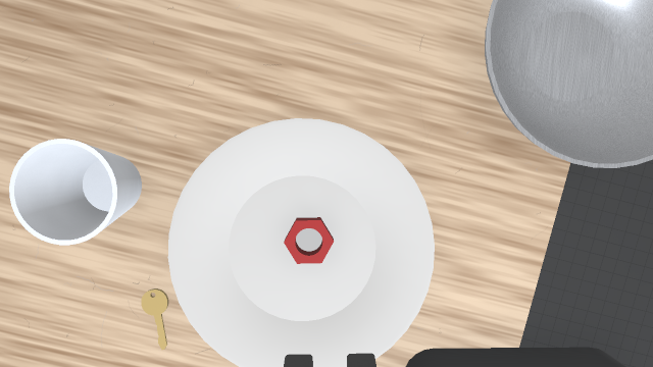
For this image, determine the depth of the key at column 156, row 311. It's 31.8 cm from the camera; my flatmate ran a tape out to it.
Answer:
31.8 cm.
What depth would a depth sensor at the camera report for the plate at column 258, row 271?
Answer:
About 31.8 cm.
